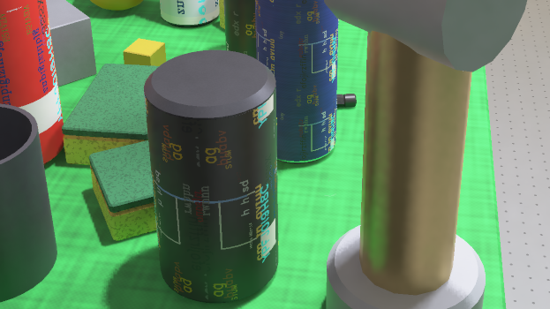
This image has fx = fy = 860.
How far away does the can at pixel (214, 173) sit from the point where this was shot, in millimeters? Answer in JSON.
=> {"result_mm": 417}
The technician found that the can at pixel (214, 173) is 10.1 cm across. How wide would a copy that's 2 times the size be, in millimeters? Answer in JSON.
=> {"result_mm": 202}
